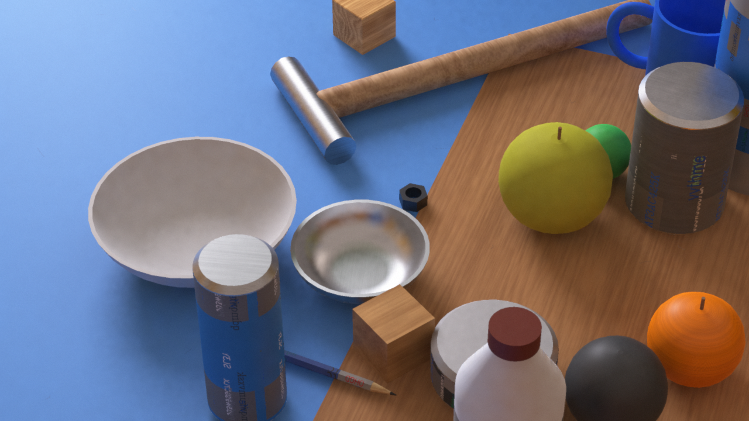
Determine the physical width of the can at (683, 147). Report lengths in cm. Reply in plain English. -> roughly 7 cm
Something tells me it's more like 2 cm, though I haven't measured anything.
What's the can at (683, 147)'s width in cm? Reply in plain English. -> 7 cm wide.
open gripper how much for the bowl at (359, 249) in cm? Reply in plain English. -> Roughly 10 cm.
